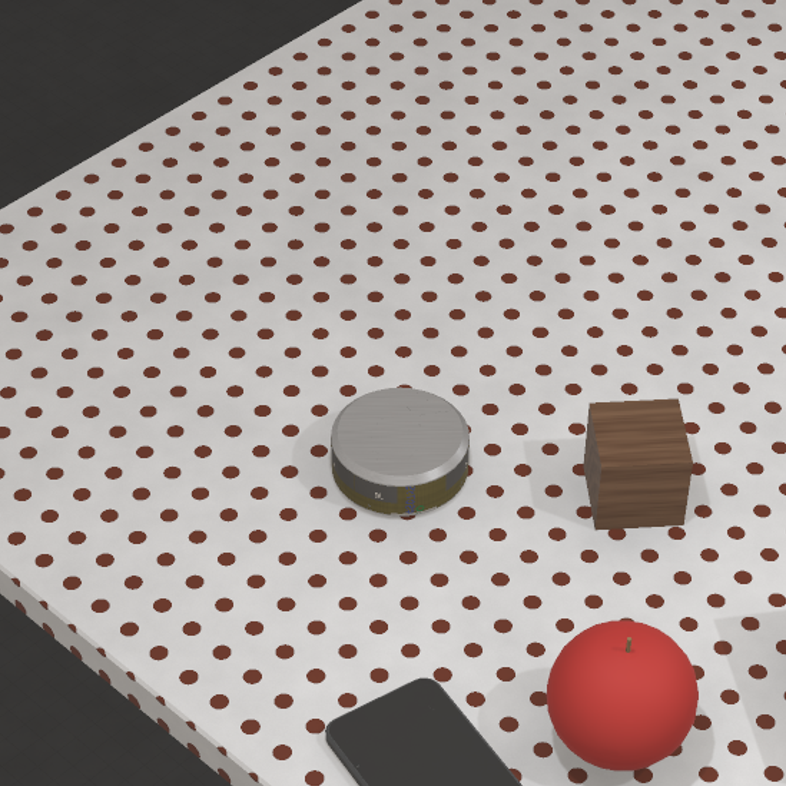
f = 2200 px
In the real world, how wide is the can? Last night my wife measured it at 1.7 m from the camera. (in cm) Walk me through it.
Distance ≈ 170.0 cm (given)
Edge pixels: (331, 452), (468, 452)
Span in the image = 468 − 331 = 137 px
True span = distance × span in the image ÷ focal length = 170.0 × 137 ÷ 2200 = 10.6 cm
